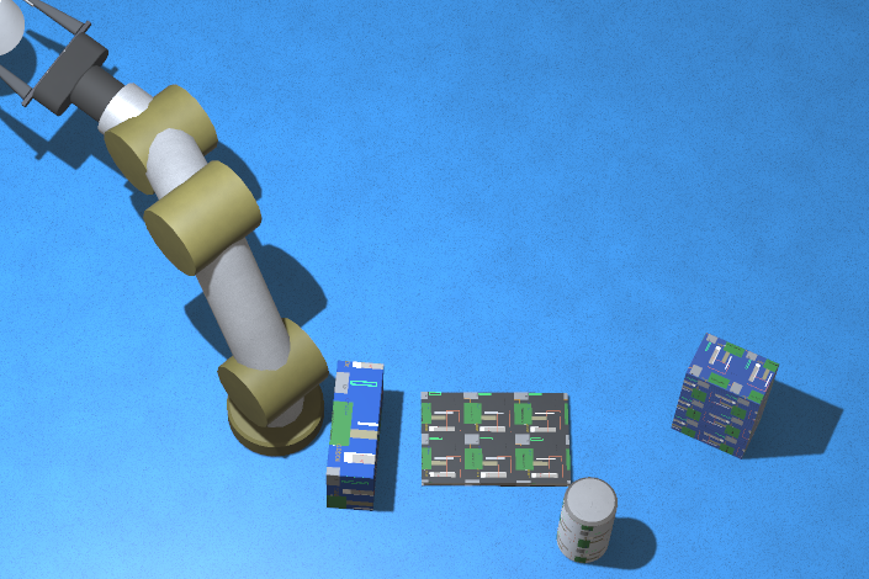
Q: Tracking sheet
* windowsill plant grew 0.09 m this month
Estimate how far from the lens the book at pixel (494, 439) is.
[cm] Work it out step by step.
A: Physical size ≈ 18.9 cm
Edge pixels: (422, 439), (568, 439)
Size in the image = 568 - 422 = 146 px
Focal length ≈ 2320 px
Distance from the camera = focal length × physical size / size in the image = 2320 × 18.9 / 146 = 300.3 cm
